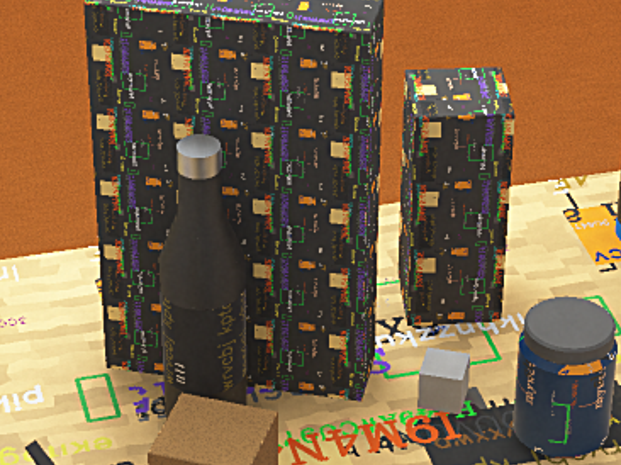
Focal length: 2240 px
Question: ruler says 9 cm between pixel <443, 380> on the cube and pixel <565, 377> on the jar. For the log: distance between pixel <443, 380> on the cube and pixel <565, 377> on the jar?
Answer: 9 cm

